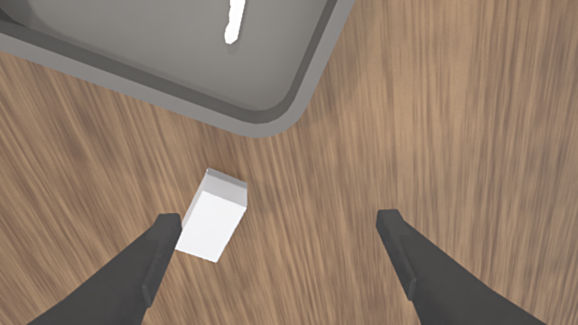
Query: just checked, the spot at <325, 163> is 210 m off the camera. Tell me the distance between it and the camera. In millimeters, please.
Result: It looks closer to 208 millimeters, so I'd double-check that 210 m.
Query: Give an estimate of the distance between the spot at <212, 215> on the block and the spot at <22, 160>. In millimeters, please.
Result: Roughly 109 millimeters.
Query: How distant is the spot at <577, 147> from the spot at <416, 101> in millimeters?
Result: Roughly 117 millimeters.
